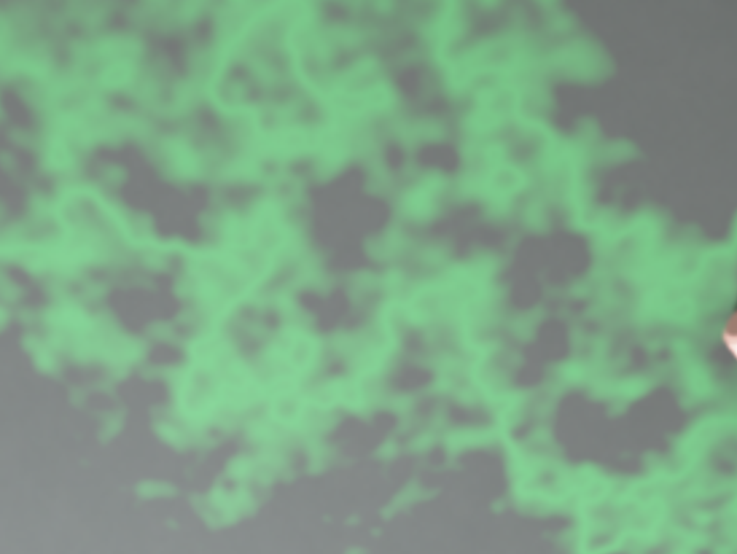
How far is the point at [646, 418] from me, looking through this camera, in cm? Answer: 25.2 cm
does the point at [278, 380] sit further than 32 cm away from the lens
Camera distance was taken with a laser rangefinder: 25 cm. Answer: no
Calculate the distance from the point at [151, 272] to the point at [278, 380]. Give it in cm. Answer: 3.1 cm
